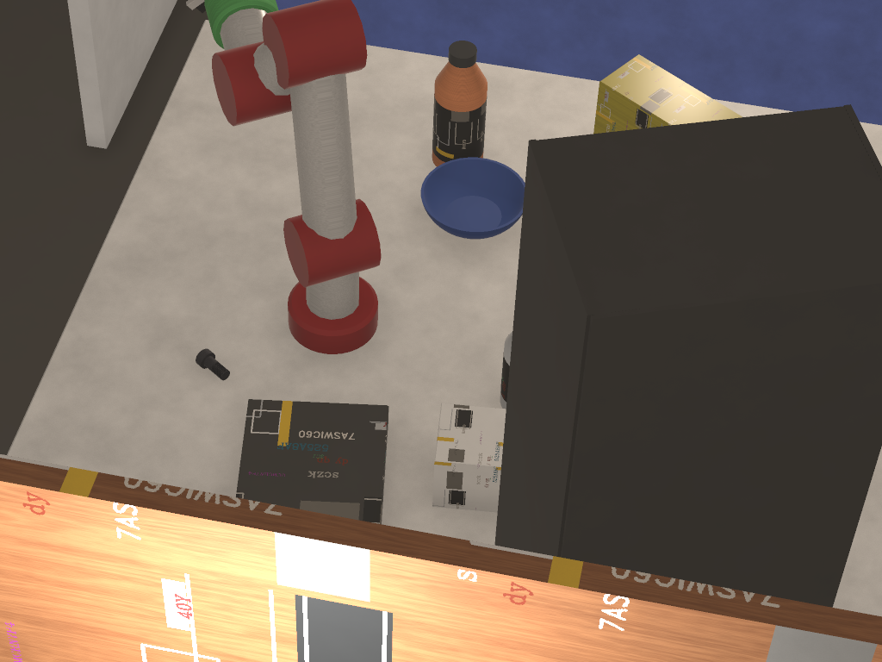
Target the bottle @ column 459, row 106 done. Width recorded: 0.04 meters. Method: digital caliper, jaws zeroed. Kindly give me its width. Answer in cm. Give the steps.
Real size ~ 4.0 cm (from the question)
There's nothing to calculate: the width is 4.0 cm.
